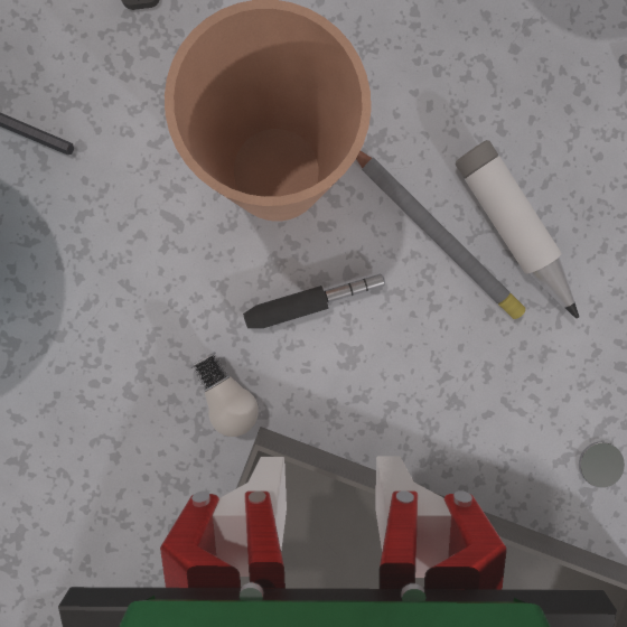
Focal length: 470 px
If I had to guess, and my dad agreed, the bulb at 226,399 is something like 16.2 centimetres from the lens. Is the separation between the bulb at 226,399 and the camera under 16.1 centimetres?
No.

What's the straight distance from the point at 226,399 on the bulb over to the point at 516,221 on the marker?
15.8 centimetres.

